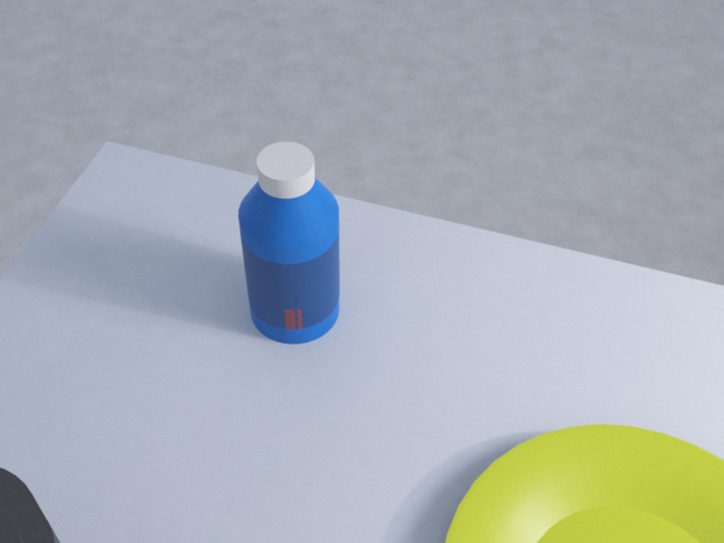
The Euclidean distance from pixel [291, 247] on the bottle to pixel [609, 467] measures 8.2 inches.
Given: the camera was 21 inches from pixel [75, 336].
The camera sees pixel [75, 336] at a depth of 21 inches.
